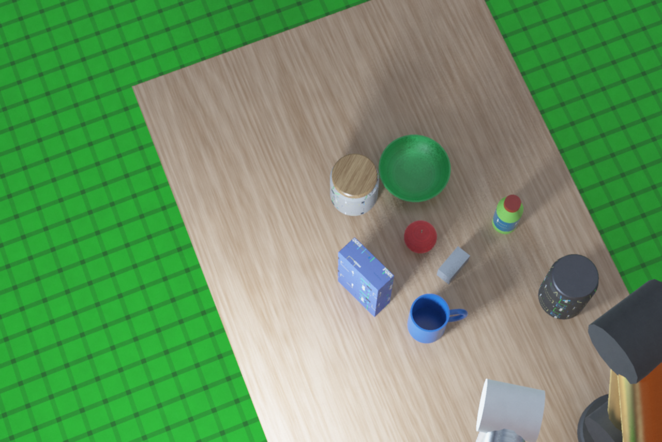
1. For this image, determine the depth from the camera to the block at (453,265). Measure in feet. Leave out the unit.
7.4
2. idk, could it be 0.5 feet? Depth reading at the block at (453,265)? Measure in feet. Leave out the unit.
7.4
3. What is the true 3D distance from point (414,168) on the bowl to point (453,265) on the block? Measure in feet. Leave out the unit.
0.7
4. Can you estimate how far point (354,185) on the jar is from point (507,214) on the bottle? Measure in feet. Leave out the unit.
0.9
